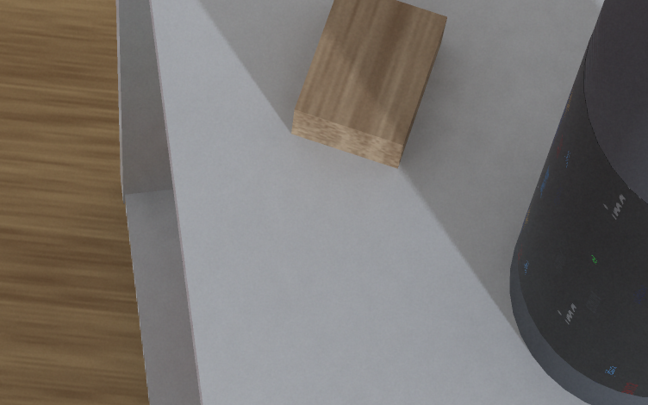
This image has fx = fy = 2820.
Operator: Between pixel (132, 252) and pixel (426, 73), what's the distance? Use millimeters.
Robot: 344 millimeters
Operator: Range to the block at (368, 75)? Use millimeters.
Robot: 602 millimeters
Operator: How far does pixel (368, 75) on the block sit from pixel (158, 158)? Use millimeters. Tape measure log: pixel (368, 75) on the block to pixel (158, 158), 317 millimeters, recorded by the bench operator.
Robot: 317 millimeters
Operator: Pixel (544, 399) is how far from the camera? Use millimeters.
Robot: 593 millimeters
